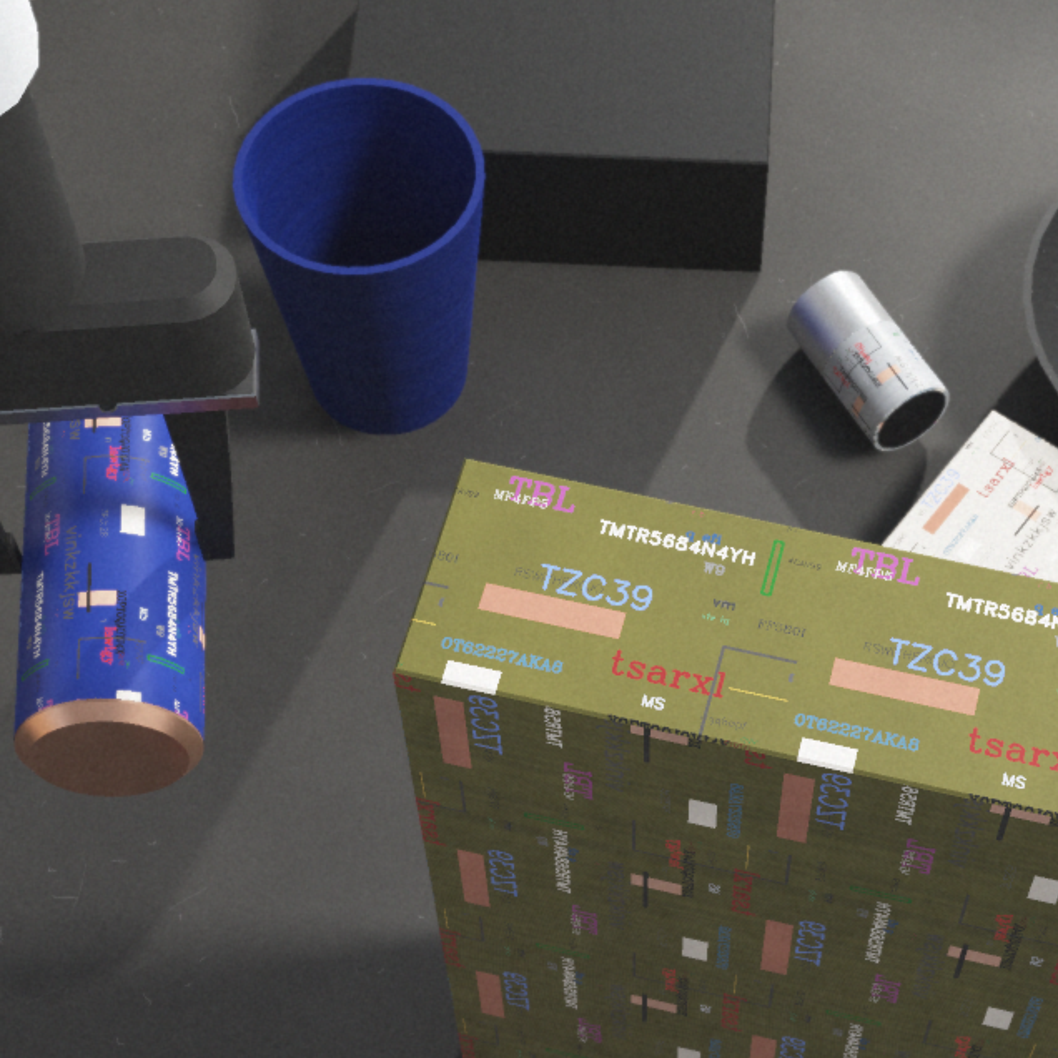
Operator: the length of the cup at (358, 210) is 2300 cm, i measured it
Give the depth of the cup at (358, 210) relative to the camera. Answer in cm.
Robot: Depth: 88.7 cm.
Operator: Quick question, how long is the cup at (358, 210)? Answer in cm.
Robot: Roughly 12.6 cm. The 2300 cm figure must have the wrong number or unit.
